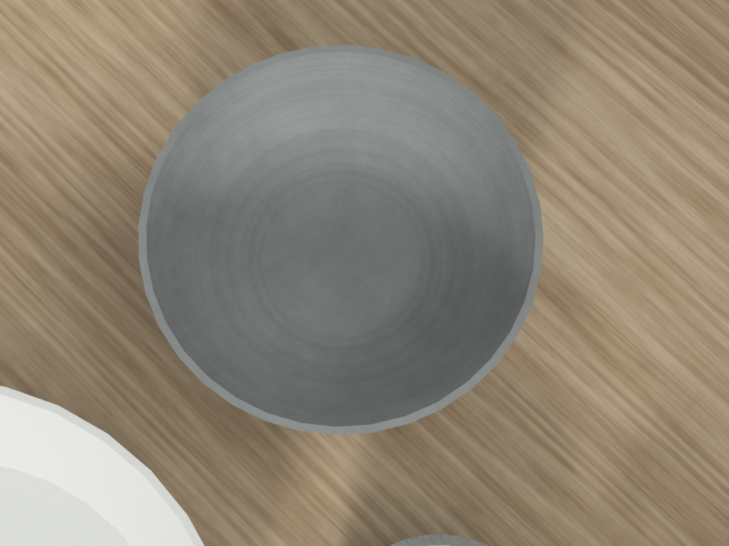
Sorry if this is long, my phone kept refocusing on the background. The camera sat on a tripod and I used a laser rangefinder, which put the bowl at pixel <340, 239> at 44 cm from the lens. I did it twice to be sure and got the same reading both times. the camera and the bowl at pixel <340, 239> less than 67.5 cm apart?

yes

